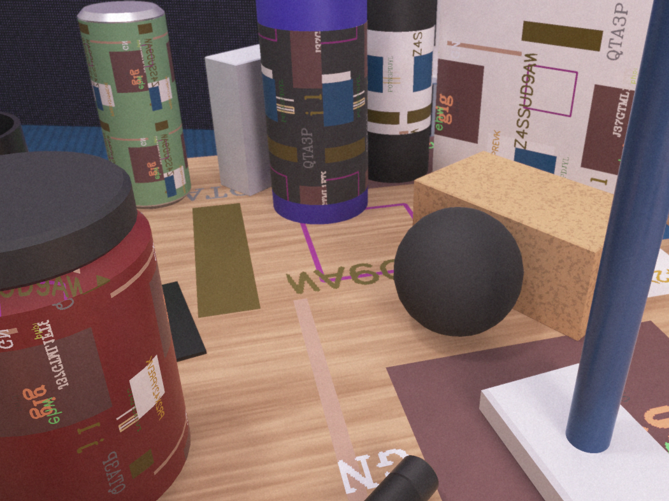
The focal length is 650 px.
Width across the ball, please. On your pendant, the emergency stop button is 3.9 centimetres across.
Roughly 6.3 centimetres
